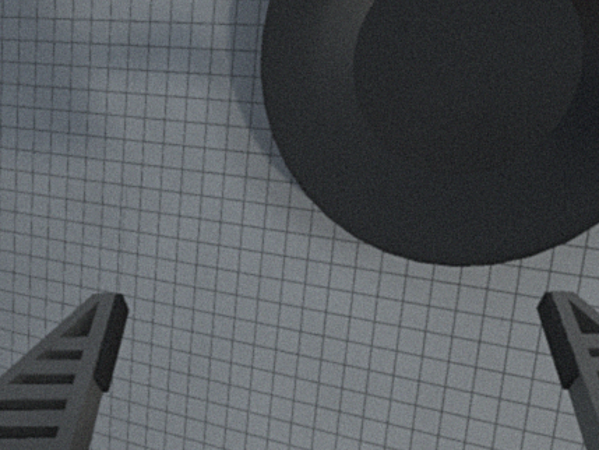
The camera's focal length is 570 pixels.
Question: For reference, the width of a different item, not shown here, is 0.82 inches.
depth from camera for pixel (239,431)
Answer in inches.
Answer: 10.4 inches

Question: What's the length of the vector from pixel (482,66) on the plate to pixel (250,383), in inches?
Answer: 6.6 inches

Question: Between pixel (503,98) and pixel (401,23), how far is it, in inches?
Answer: 1.9 inches

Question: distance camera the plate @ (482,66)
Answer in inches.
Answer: 8.2 inches

